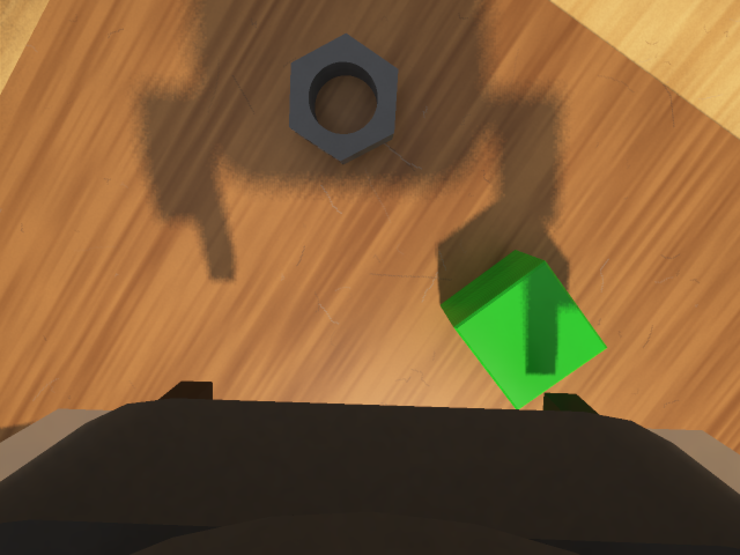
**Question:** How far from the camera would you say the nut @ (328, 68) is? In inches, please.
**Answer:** Seen from the camera, the nut @ (328, 68) lies at a depth of 6.1 inches.

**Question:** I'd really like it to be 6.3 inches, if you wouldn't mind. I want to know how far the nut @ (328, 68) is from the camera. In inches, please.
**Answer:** The z-distance from the camera to the nut @ (328, 68) is 6.1 inches.

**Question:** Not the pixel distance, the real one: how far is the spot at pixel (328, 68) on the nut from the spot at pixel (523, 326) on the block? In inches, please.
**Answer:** The Euclidean distance from the spot at pixel (328, 68) on the nut to the spot at pixel (523, 326) on the block measures 3.8 inches.

